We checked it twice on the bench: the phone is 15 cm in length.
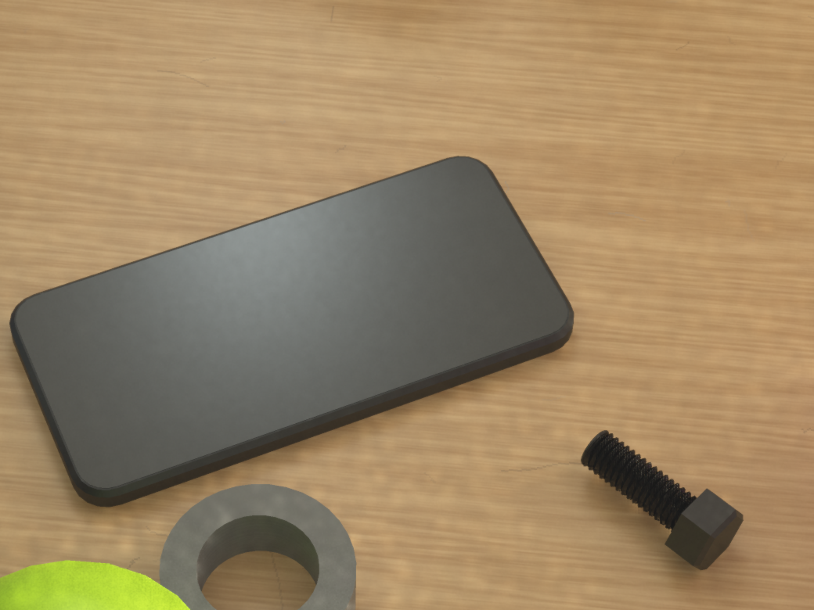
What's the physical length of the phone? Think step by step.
Physical size = 15.0 cm, as given
Answer: 15.0 cm
